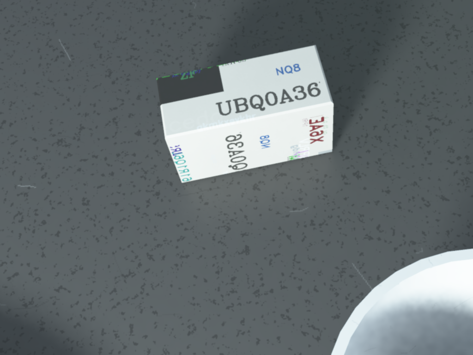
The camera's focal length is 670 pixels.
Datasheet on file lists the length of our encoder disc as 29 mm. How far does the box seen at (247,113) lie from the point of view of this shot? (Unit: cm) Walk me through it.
Real size ≈ 7.0 cm
Edges: (164, 131), (331, 96)
Size in the image = √((331 - 164)² + (131 - 96)²) = 171 px
Depth = focal length · real size / size in the image = 670 · 7.0 / 171 = 27.4 cm
